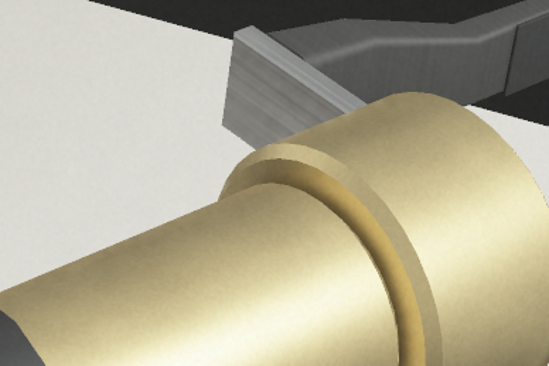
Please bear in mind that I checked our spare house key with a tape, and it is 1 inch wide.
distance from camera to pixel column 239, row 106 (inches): 23
